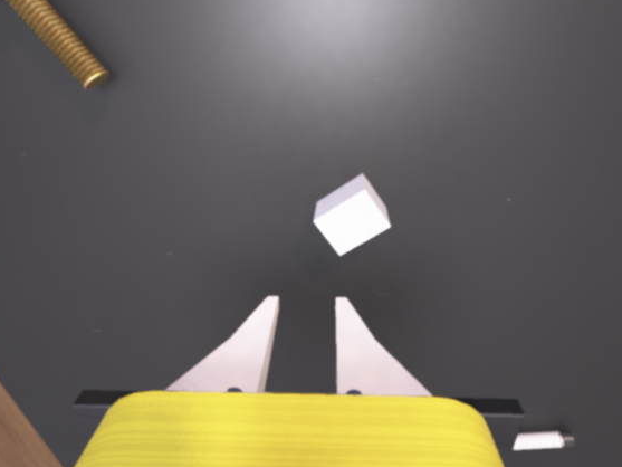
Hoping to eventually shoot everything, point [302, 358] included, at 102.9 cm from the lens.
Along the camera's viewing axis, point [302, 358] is 30.4 cm out.
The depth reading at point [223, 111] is 22.1 cm.
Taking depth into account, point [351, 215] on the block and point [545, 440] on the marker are 26.3 cm apart.
